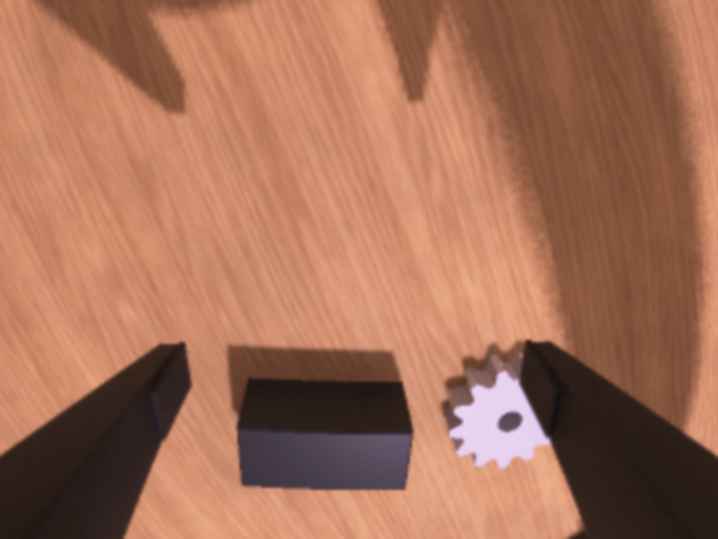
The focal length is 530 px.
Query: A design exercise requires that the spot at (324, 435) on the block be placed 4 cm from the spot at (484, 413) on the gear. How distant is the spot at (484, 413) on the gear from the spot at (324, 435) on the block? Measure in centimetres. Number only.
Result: 6.9
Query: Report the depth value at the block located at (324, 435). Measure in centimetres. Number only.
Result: 18.5
